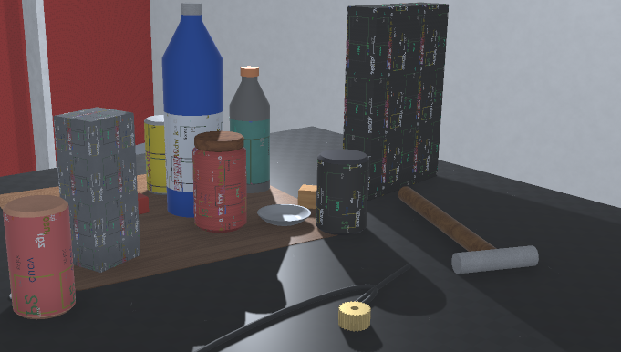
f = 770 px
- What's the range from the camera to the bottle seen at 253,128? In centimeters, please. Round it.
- ~125 cm
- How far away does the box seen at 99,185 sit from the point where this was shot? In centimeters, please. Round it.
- ~92 cm
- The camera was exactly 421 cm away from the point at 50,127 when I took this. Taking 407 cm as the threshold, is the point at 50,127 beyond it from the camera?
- Yes
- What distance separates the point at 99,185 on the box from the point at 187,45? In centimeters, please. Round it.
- ~29 cm
